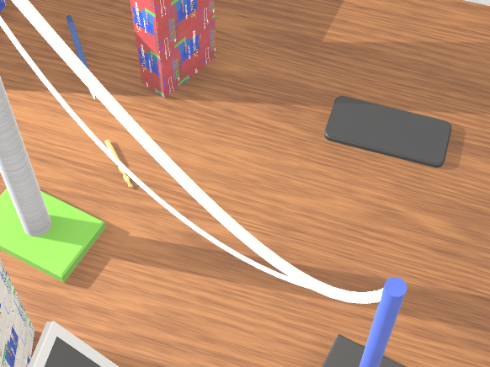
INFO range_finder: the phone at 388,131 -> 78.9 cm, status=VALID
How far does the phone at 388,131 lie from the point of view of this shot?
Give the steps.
Distance from the camera = 78.9 cm (your figure)
There's nothing to calculate: the depth is 78.9 cm.
